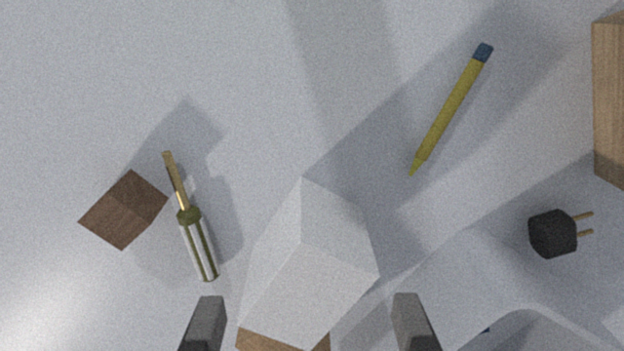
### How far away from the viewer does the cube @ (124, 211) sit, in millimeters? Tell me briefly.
Depth: 222 mm.

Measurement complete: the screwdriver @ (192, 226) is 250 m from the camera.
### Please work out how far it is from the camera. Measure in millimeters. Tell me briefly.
It looks closer to 250 mm, so I'd double-check that 250 m.

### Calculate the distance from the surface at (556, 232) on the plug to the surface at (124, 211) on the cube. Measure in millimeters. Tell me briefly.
They're about 323 mm apart.

